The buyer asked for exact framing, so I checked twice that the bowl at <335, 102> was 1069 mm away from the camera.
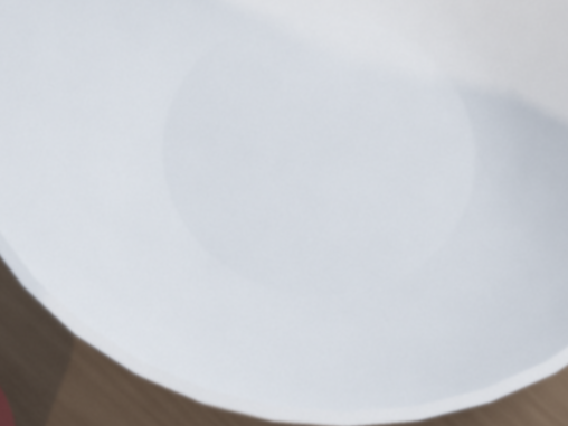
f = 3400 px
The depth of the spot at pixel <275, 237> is 1049 mm.
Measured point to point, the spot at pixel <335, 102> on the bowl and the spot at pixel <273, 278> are 64 mm apart.
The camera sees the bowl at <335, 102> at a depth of 1069 mm.
